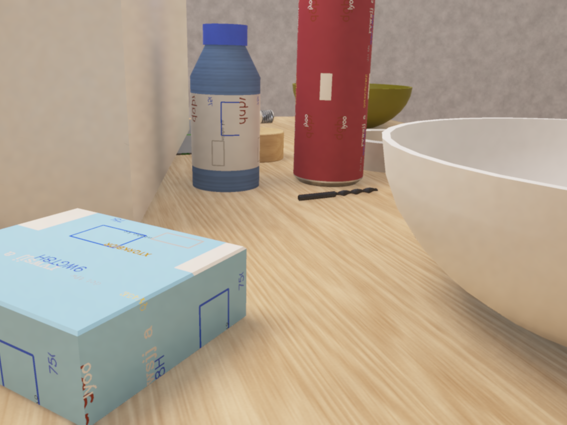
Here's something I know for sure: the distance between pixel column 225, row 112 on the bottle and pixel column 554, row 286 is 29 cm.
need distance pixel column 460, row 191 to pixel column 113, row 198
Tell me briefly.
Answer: Straight line: 20.4 cm.
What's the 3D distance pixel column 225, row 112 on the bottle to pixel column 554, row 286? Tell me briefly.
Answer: From what you told me, 29 cm.
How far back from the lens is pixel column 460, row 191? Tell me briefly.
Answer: It's 16.2 cm away.
